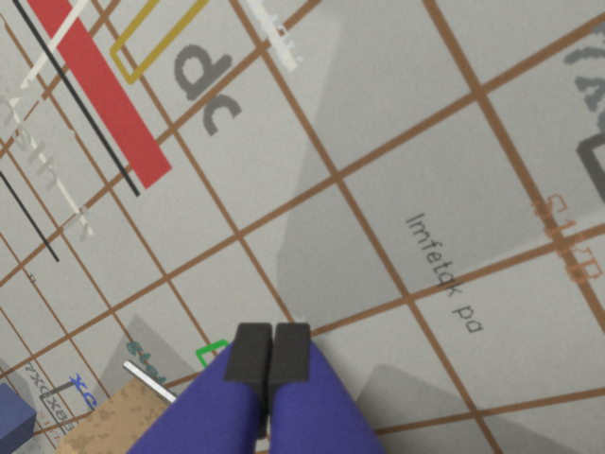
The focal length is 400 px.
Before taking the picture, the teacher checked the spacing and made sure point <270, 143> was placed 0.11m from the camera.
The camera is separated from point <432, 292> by 0.105m.
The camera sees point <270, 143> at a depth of 0.11m.
